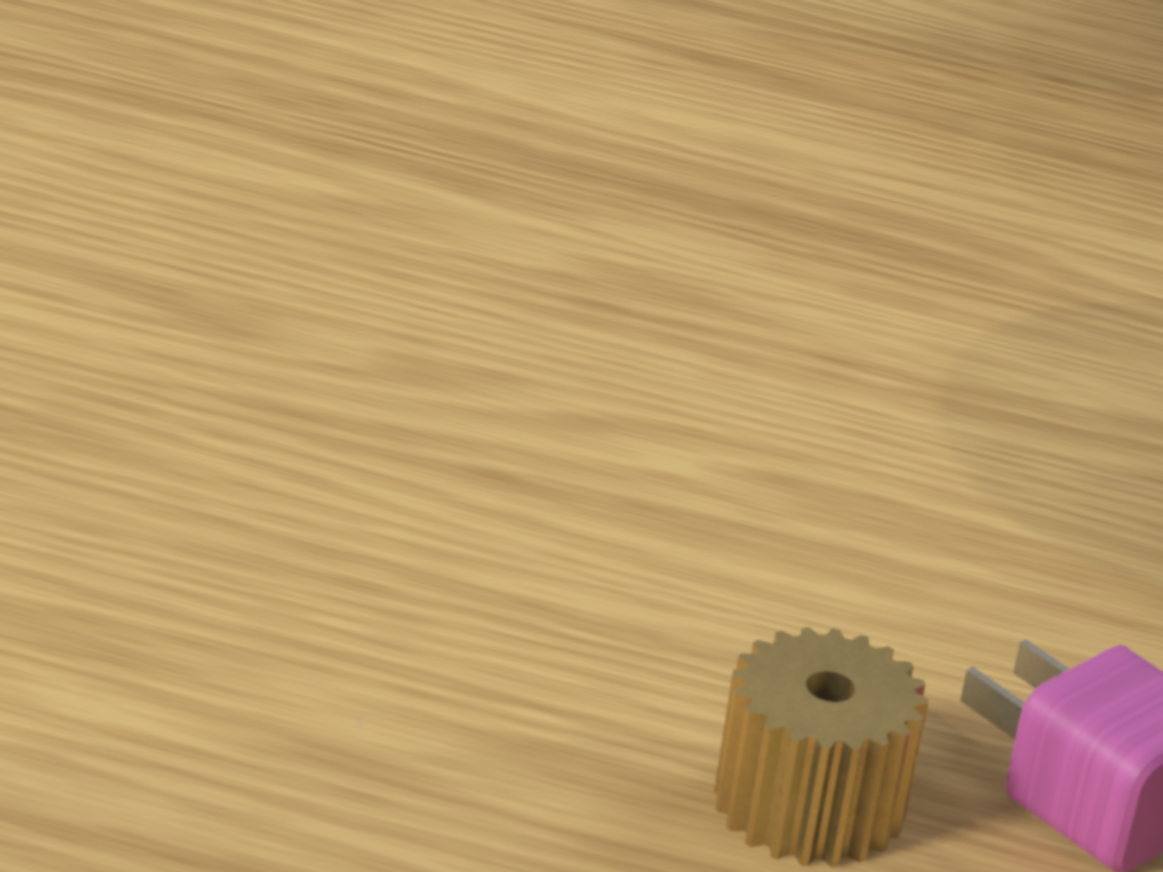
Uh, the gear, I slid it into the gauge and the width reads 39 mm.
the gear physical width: 39 mm
